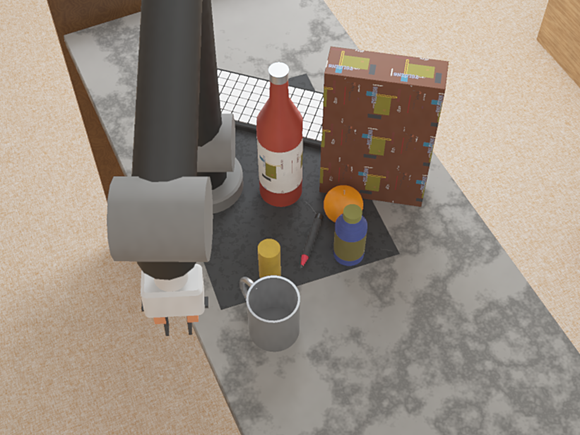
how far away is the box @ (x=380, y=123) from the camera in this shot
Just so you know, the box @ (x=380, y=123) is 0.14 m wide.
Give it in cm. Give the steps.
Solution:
Physical size = 14.0 cm, as given
Opposite edges: (322, 119), (436, 134)
Apparent size = √((436 − 322)² + (134 − 119)²) = 115 px
Focal length ≈ 870 px
Depth = focal length × physical size ÷ apparent size = 870 × 14.0 ÷ 115 = 105.9 cm
